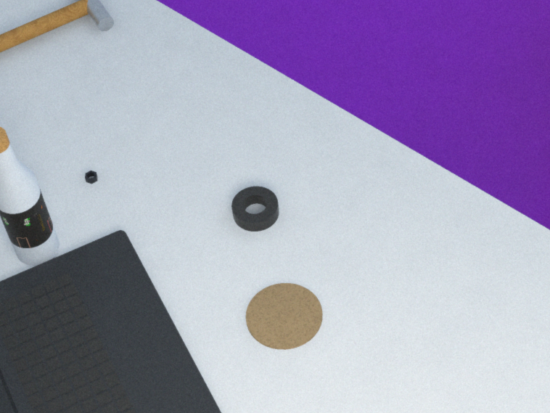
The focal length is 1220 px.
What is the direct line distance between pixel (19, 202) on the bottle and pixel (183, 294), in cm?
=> 24cm.
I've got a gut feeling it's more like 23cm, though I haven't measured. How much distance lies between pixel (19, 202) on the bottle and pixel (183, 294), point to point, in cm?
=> 24cm.
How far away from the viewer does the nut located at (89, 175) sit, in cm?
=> 171cm.
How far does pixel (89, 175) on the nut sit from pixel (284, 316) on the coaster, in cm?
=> 37cm.
